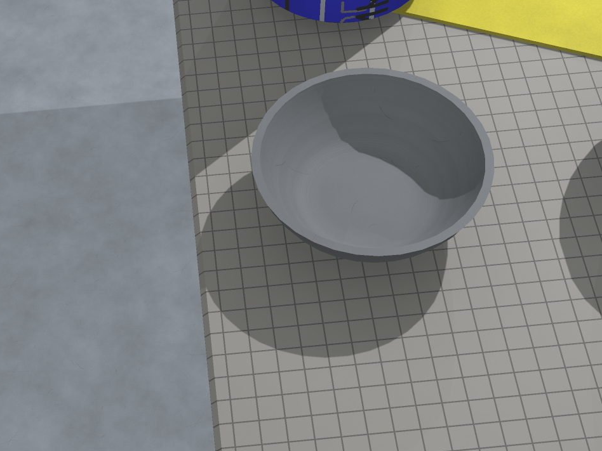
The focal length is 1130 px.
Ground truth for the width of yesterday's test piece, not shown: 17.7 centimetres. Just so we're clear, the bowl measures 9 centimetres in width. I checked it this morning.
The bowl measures 9 centimetres across.
